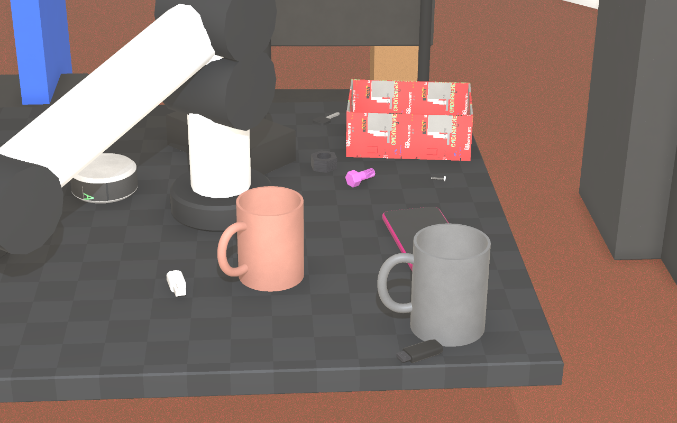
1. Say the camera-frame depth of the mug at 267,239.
Approximately 1.36 m
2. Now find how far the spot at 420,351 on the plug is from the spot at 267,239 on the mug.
Approximately 0.22 m
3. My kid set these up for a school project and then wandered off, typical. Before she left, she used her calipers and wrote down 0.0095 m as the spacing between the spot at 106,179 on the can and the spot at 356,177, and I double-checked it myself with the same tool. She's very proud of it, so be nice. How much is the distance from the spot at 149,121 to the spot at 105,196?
Approximately 0.27 m
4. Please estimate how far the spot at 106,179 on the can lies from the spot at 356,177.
About 0.32 m, going by the photo. Is 0.0095 m a typo?
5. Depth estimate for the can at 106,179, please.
Approximately 1.57 m
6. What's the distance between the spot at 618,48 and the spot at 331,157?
Approximately 1.67 m
